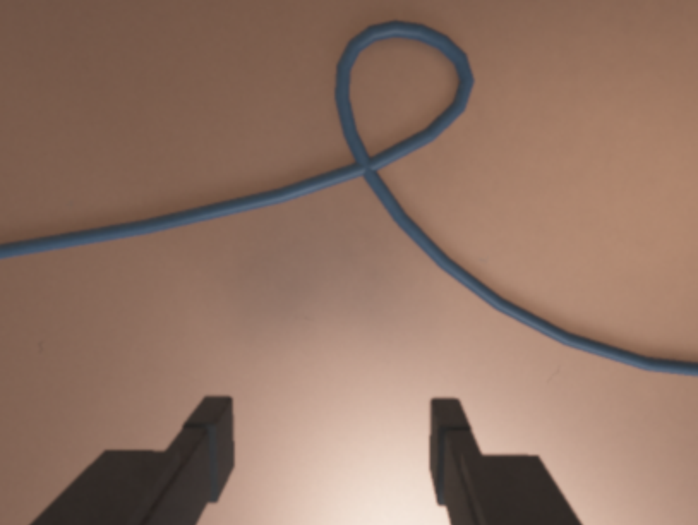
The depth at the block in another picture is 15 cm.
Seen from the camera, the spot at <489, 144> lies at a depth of 22 cm.
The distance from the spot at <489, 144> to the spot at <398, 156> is 4 cm.
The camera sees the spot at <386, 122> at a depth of 21 cm.
